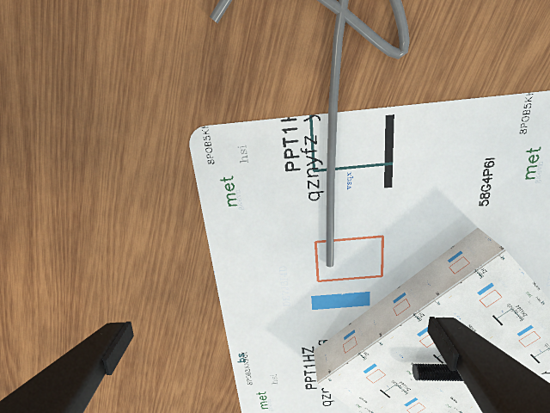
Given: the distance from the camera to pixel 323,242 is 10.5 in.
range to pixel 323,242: 10.5 in
